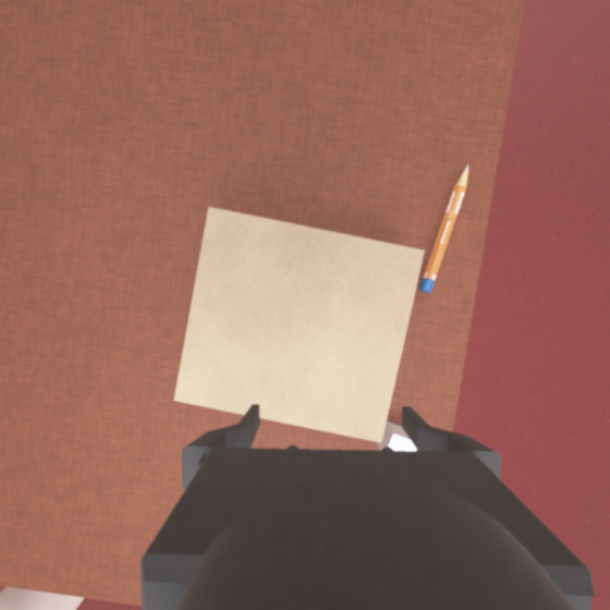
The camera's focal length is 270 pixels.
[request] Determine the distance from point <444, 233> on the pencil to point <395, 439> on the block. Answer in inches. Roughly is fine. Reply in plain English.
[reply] The distance is about 7 inches.
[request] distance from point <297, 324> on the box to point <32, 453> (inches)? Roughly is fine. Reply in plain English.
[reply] roughly 12 inches
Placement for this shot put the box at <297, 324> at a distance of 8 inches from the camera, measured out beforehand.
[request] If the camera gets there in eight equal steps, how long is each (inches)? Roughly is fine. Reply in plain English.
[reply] Going by the figure you gave, it's 1 inch.
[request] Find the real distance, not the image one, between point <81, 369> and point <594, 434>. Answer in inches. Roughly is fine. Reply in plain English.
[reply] Straight line: 56 inches.
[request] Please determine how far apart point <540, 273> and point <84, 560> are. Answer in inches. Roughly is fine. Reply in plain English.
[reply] Straight line: 49 inches.
